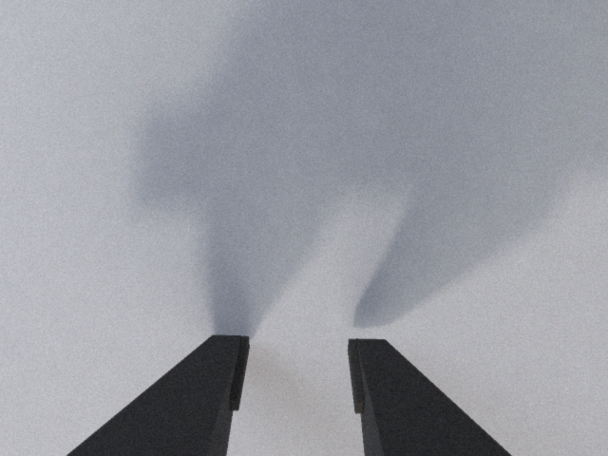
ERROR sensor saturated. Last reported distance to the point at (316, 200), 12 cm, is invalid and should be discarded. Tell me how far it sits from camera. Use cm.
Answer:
11.8 cm
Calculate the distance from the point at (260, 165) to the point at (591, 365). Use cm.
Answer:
11.4 cm
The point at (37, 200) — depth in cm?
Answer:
11.1 cm
